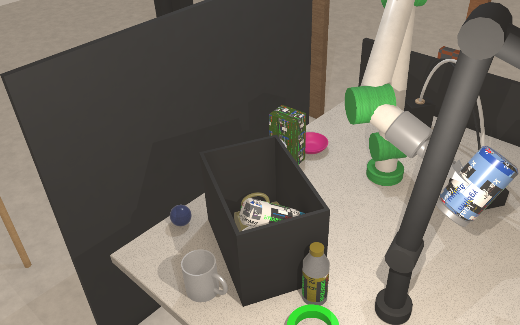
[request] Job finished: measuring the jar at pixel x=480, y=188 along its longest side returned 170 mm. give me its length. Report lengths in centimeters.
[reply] 17 cm
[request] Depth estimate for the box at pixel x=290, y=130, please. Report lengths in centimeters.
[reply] ~156.4 cm
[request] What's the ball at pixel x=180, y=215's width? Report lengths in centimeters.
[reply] ~6.2 cm
